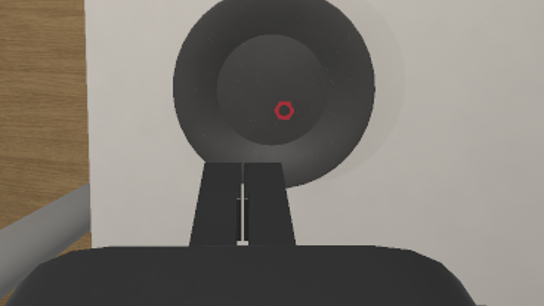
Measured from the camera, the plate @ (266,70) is 31.2 cm away.
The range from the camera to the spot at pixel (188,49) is 30.1 cm.
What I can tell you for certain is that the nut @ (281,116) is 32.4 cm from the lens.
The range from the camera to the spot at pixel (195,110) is 32.9 cm.
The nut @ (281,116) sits 32.4 cm from the camera.
